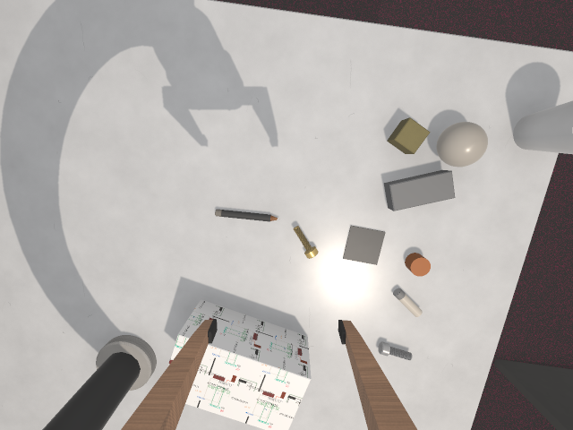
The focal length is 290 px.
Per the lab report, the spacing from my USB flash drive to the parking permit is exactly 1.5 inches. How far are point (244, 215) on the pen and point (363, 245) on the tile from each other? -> around 7.1 inches
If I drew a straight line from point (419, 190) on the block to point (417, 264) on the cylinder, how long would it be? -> around 4.2 inches
